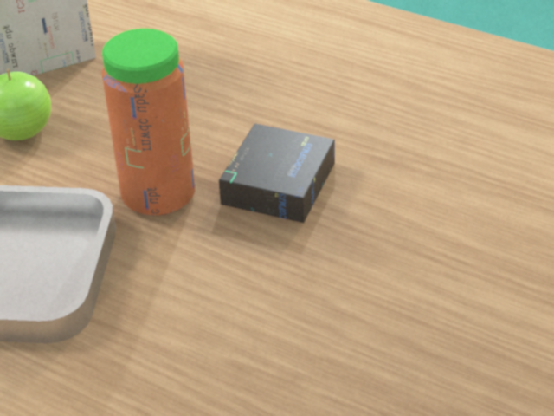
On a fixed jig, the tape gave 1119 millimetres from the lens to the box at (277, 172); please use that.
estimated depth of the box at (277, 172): 1119 millimetres.
